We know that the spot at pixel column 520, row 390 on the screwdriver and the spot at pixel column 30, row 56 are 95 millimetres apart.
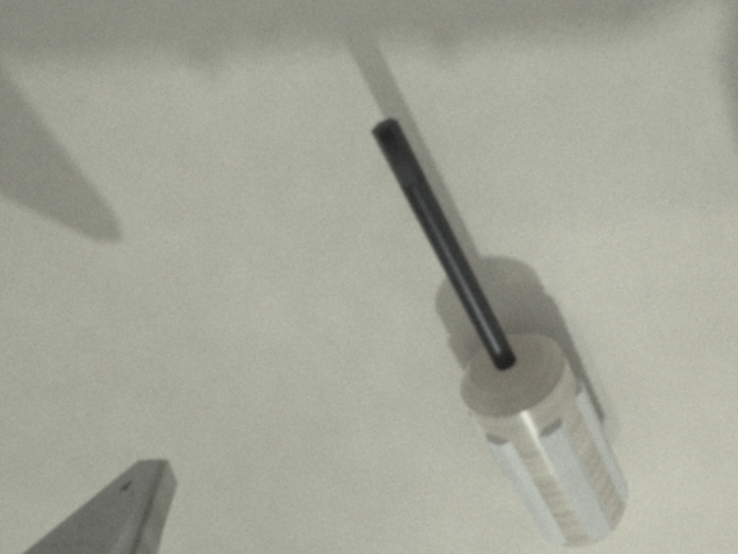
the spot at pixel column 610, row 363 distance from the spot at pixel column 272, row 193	76 millimetres.
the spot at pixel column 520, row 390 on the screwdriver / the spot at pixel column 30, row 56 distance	95 millimetres.
